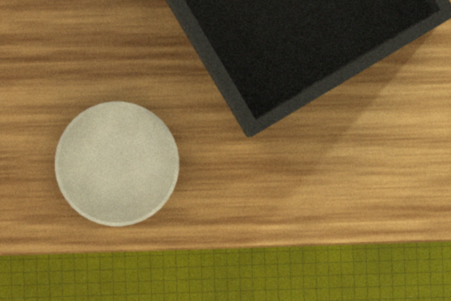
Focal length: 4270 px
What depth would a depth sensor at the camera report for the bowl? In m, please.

around 3.71 m

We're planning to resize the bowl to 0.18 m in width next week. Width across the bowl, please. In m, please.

around 0.11 m

